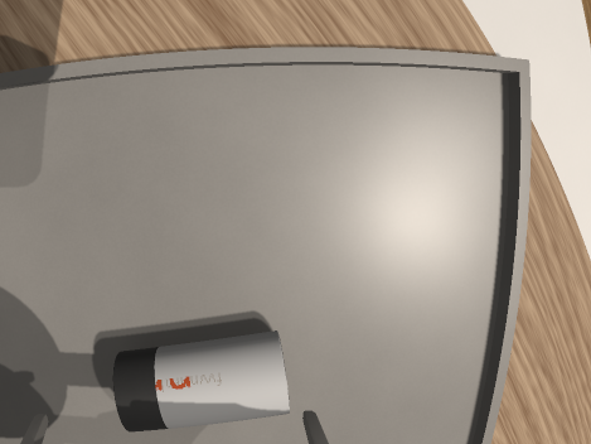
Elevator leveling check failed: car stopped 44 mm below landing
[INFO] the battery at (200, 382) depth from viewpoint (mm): 129
